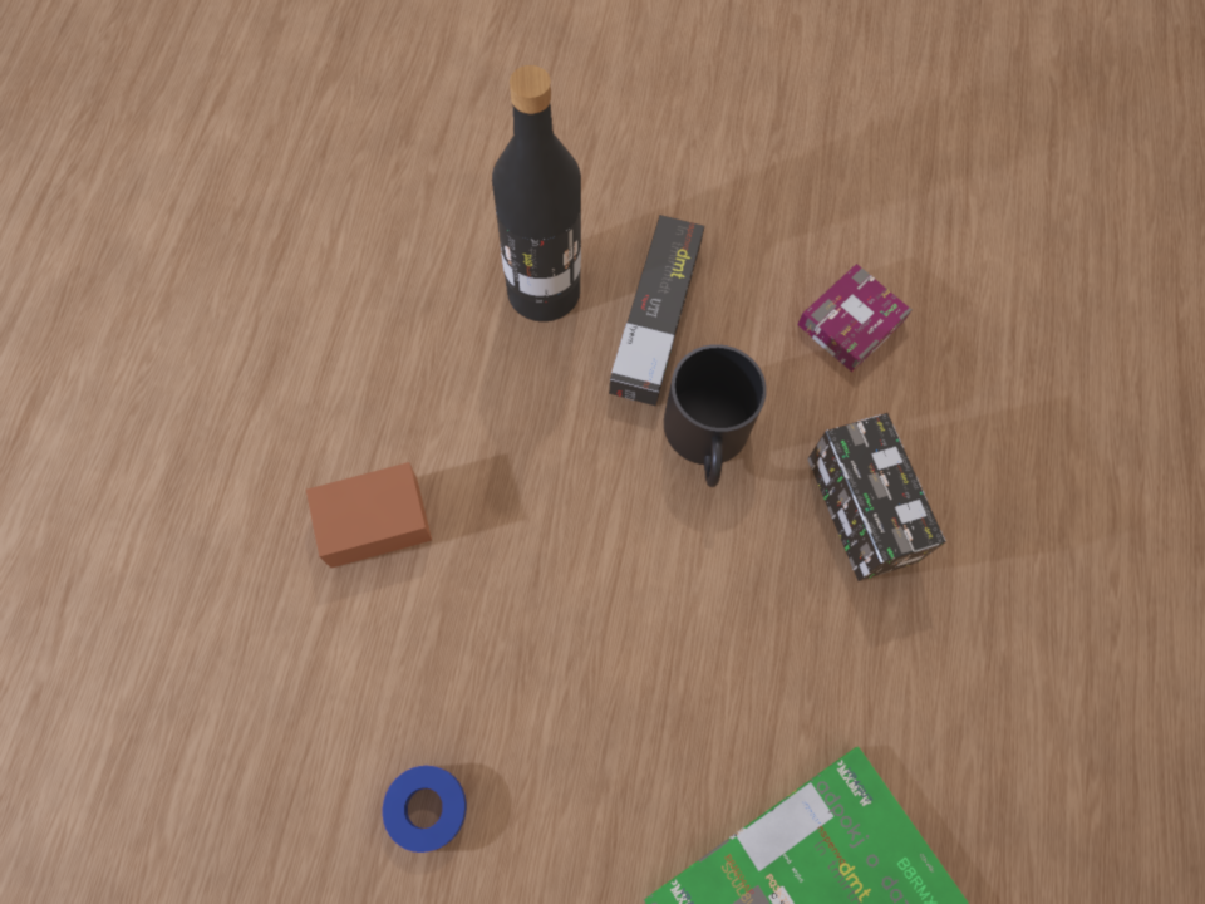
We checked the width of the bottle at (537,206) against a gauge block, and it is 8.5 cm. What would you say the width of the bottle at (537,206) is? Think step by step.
Physical span = 8.5 cm, as given
So the width is 8.5 cm.
